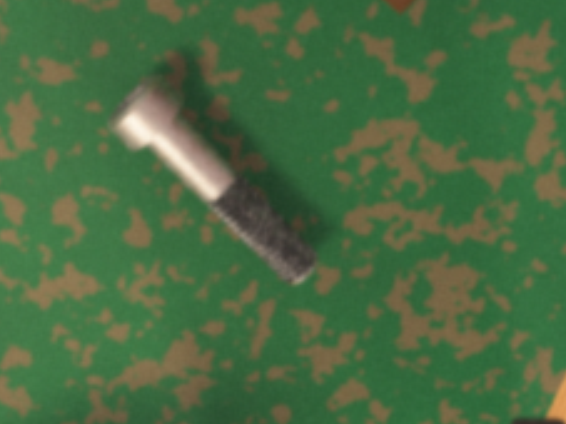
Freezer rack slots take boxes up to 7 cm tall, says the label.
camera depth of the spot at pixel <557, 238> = 27 cm
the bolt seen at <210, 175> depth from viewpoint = 24 cm
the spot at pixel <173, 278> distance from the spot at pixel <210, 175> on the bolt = 4 cm
